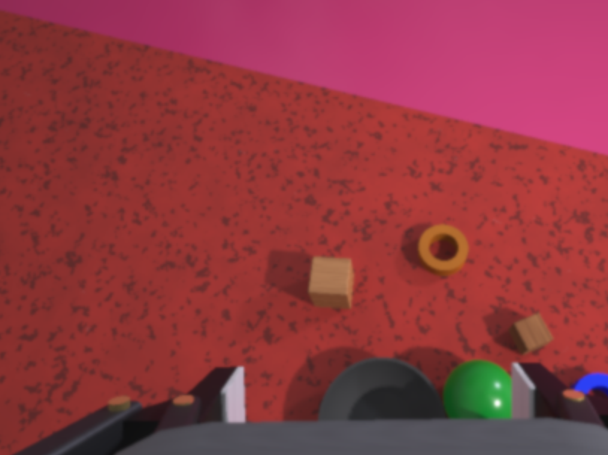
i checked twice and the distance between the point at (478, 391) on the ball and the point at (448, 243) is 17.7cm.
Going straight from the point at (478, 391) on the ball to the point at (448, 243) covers 17.7cm.
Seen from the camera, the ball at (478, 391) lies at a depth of 43.7cm.
